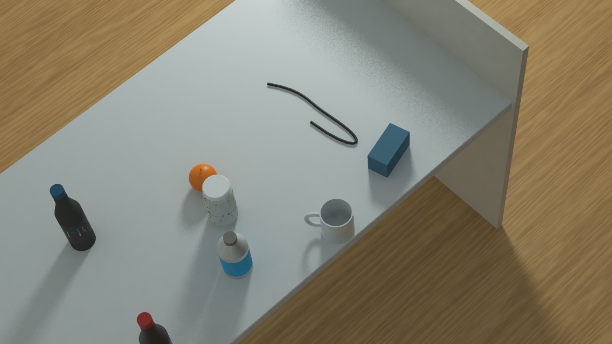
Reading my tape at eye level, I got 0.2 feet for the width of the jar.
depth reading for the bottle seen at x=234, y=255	7.3 feet.
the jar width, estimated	0.2 feet.
